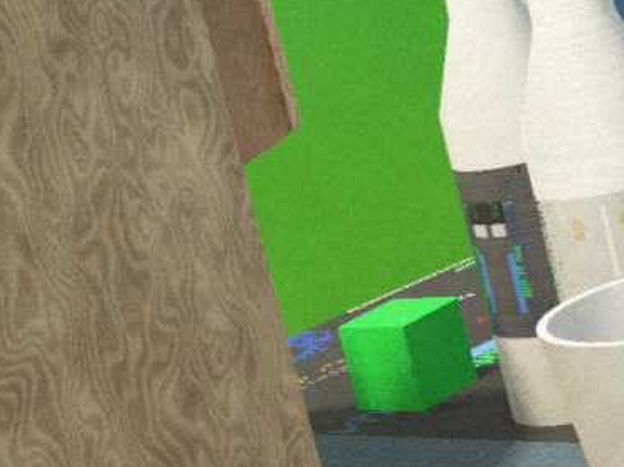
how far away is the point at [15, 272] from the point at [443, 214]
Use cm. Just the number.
363.6
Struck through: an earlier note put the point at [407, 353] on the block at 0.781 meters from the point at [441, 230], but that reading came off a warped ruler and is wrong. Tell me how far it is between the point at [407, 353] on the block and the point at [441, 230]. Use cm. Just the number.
321.1
